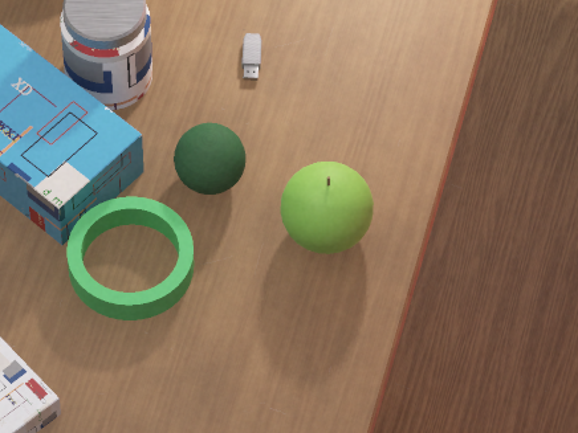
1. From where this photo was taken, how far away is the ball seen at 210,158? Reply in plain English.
About 217 centimetres.
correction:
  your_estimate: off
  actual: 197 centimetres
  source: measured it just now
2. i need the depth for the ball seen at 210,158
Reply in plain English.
197 centimetres.
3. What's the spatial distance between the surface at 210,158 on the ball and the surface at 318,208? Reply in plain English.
It comes to 9 centimetres.
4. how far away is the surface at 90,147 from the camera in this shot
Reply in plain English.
The camera is 197 centimetres from the surface at 90,147.
